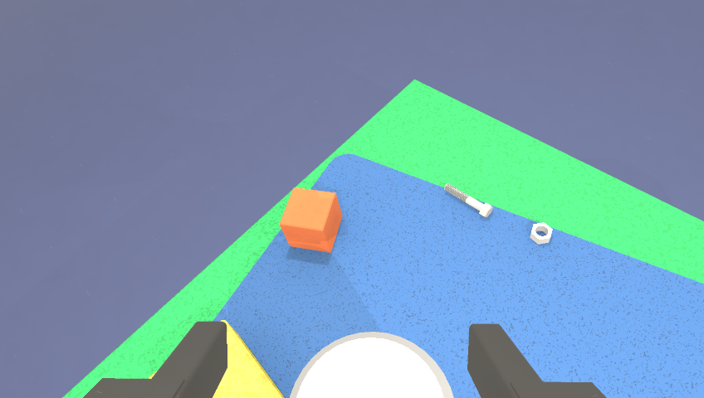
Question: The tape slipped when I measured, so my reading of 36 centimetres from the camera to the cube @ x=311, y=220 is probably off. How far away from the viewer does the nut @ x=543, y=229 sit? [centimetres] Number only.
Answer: 35.8

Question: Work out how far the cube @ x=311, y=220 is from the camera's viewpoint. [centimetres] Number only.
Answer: 35.4

